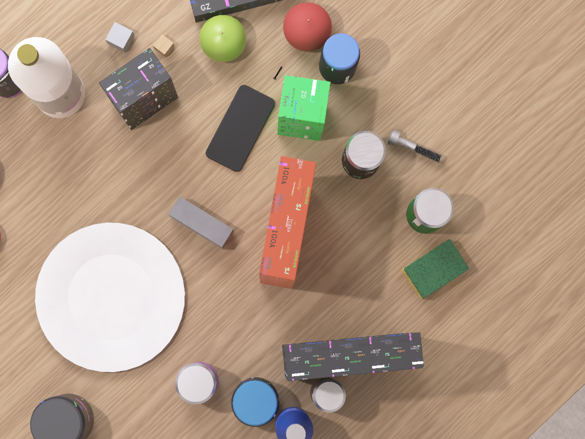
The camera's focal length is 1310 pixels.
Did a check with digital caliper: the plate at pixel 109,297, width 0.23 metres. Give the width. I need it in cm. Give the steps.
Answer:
Physical span ≈ 23.0 cm (from the question)
No estimate is needed, so the answer is 23.0 cm.
